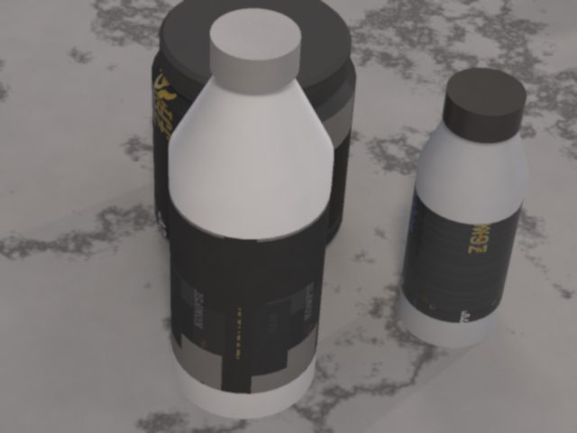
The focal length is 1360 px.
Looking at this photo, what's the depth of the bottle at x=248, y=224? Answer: 0.464m
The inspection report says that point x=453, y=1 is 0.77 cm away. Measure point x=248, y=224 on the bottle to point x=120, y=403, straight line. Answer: 0.114m
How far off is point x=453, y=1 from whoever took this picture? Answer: About 0.765m, going by the photo. Is 0.77 cm a typo?
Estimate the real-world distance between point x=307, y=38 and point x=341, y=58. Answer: 0.018m
